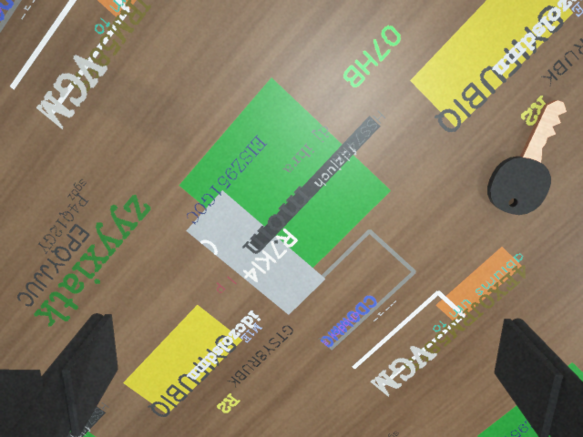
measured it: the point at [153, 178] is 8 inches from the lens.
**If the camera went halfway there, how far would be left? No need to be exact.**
4 inches

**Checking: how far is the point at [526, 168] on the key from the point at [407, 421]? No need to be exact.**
6 inches

